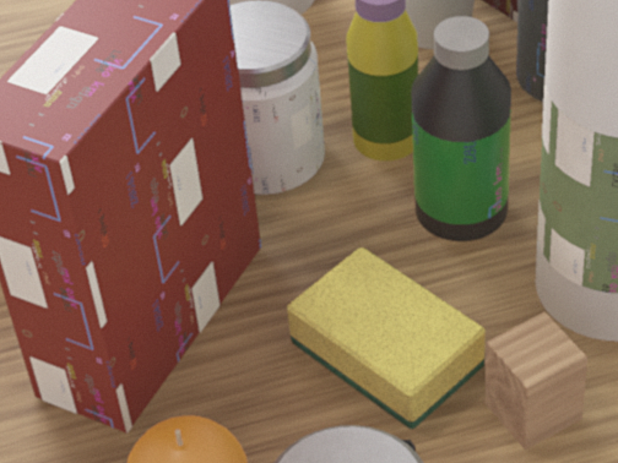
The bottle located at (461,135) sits 0.895 meters from the camera.
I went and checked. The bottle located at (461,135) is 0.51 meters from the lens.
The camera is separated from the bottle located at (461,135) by 0.51 meters.
